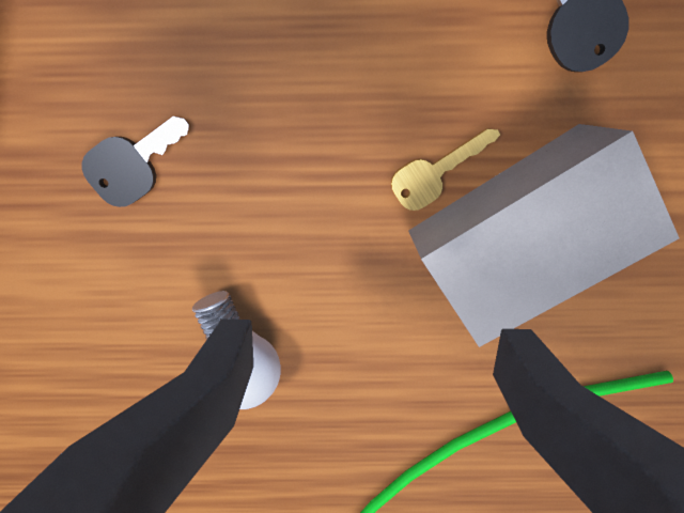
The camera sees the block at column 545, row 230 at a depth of 0.16 m.
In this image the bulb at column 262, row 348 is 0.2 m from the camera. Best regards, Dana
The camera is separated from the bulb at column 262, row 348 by 0.2 m.
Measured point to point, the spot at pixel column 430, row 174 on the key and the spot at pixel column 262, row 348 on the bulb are 0.11 m apart.
